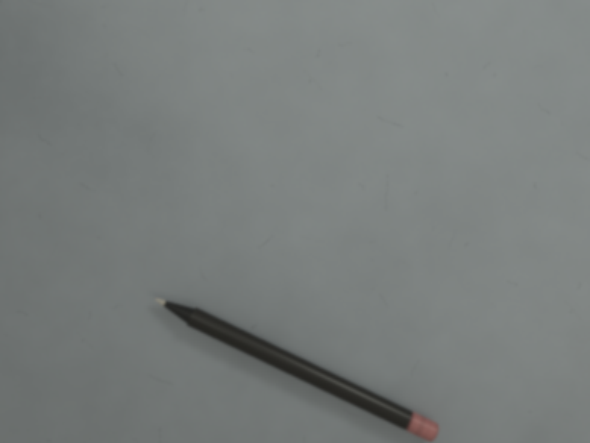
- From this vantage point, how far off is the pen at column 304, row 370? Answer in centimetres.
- Roughly 31 cm.
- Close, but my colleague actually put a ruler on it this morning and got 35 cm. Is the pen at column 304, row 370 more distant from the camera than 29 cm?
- Yes.
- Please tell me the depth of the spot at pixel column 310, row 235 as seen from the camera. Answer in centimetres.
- Roughly 35 cm.
